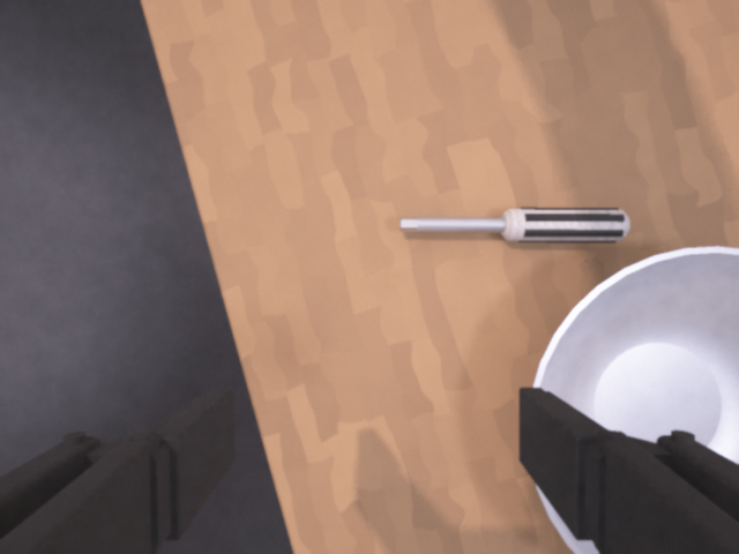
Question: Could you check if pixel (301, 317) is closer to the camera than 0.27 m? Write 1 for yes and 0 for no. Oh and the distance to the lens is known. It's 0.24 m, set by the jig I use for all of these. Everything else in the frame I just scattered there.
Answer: 1

